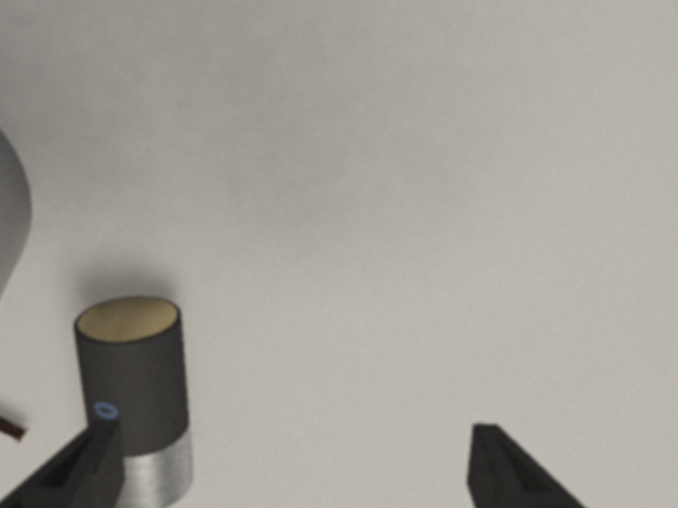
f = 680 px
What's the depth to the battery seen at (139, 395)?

158 mm

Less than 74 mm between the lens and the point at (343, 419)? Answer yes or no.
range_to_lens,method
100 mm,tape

No

